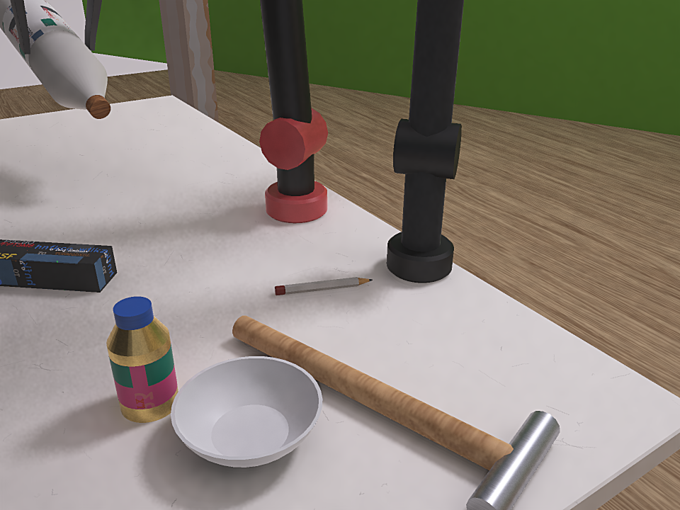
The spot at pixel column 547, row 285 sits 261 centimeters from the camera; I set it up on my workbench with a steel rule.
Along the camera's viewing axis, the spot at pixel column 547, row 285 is 261 centimeters out.
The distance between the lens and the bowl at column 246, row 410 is 69 centimeters.
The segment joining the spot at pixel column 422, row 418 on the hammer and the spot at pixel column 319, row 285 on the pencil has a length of 32 centimeters.
